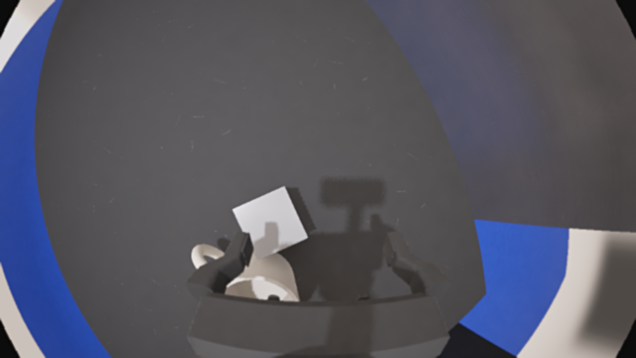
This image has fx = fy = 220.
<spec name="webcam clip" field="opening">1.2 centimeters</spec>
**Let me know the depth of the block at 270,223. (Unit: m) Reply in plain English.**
The z-distance from the camera to the block at 270,223 is 0.17 metres.

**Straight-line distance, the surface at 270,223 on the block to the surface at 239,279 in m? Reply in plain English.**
The vector from the surface at 270,223 on the block to the surface at 239,279 has a length of 0.053 metres.

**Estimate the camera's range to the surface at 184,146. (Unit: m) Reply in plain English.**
Measured from the camera, the surface at 184,146 is 0.201 metres away.

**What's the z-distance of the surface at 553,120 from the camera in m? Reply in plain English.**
The z-distance from the camera to the surface at 553,120 is 0.225 metres.

